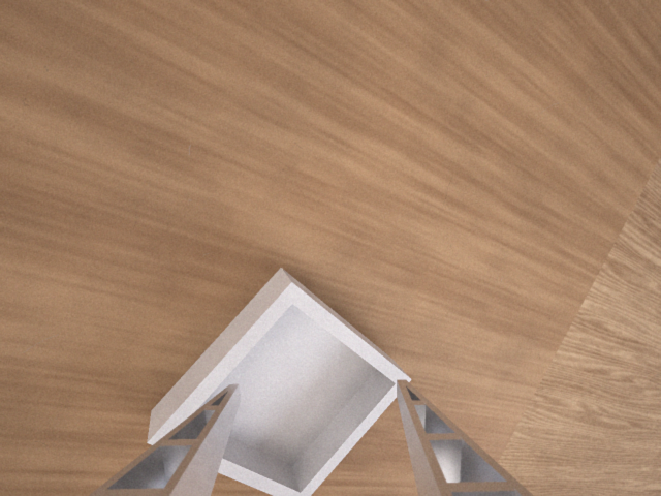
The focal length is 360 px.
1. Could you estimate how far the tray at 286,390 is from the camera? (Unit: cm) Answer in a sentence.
The camera is 19.4 centimeters from the tray at 286,390.
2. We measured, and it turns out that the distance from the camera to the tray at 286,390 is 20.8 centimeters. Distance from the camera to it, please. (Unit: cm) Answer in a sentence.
It's 20.8 centimeters away.
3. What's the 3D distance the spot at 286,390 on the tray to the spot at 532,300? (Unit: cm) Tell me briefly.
Straight line: 19.4 centimeters.
